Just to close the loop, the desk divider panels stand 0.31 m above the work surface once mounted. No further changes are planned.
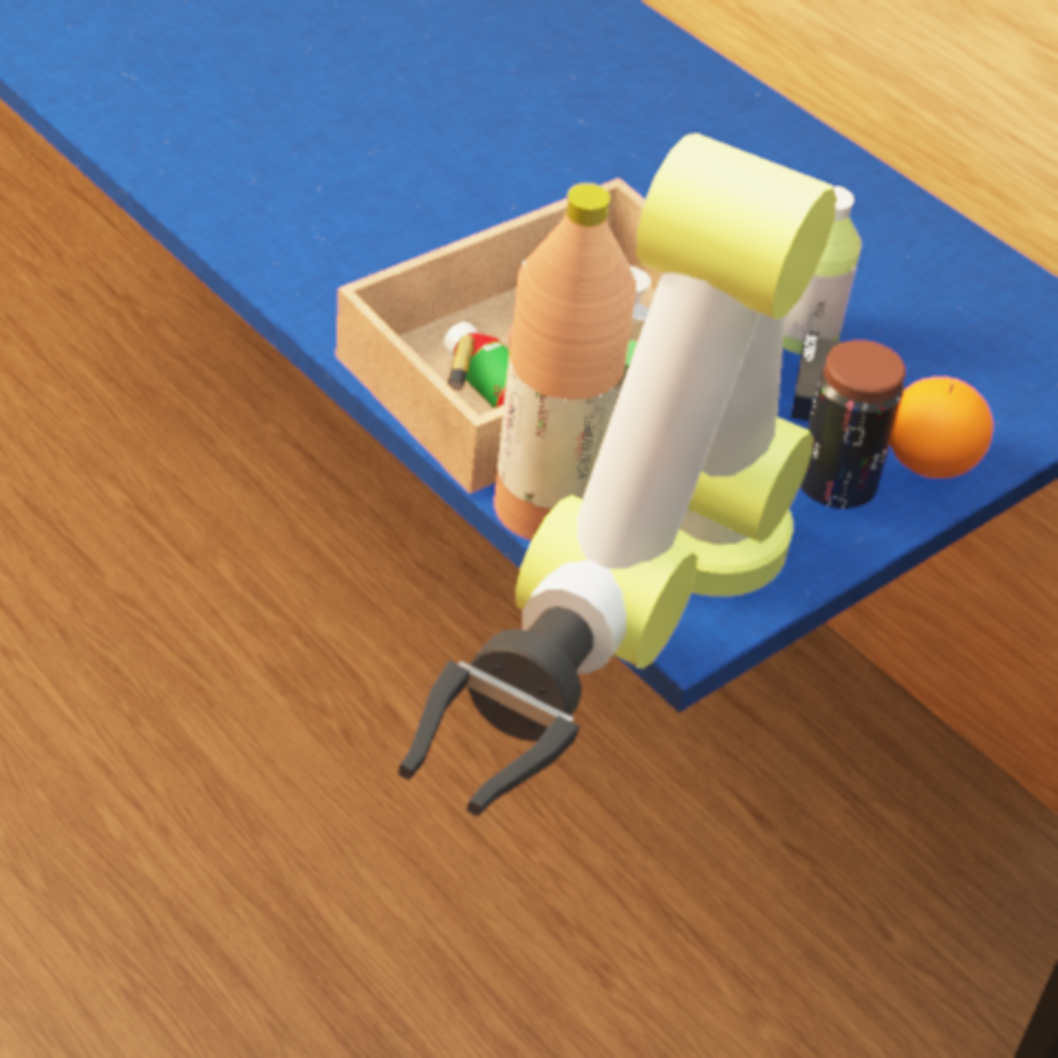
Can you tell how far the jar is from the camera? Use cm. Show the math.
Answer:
Actual span ~ 13.8 cm
Edges: (831, 505), (872, 342)
Span in pixels = sqrt((872 - 831)**2 + (505 - 342)**2) = 168 px
Focal length ~ 2260 px
Distance = focal length * actual span / span in pixels = 2260 * 13.8 / 168 = 185.6 cm
